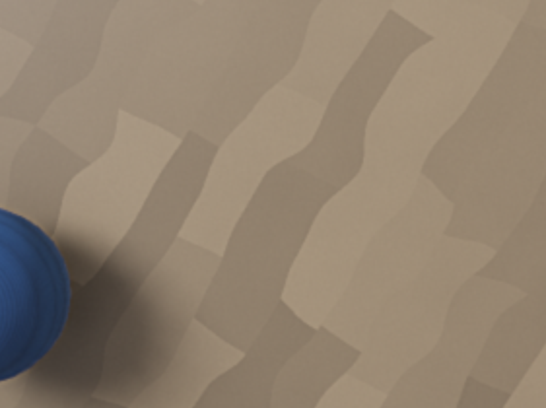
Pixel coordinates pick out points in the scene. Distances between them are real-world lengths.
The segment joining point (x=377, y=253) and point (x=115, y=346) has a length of 6.8 cm.
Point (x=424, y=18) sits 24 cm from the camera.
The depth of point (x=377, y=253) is 24.7 cm.
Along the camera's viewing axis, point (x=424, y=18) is 24 cm out.
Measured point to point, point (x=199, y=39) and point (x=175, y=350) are 7.6 cm apart.
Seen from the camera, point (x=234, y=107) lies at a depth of 24.5 cm.
